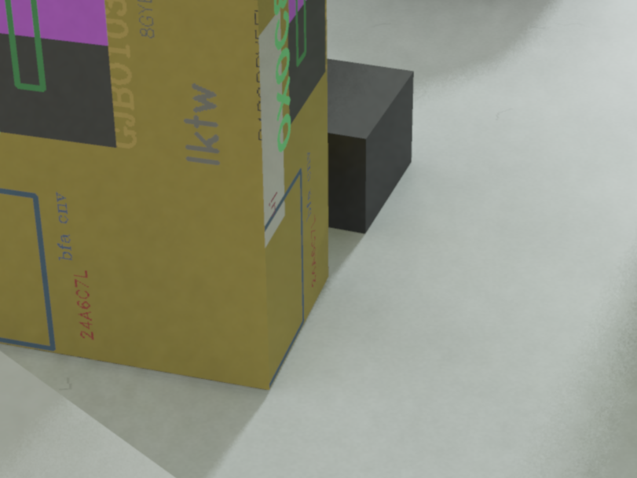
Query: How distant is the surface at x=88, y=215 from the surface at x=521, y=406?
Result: about 8.2 cm
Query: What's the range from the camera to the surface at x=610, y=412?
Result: about 28.2 cm
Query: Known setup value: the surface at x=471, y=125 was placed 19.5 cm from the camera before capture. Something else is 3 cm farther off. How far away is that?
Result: 22.5 cm
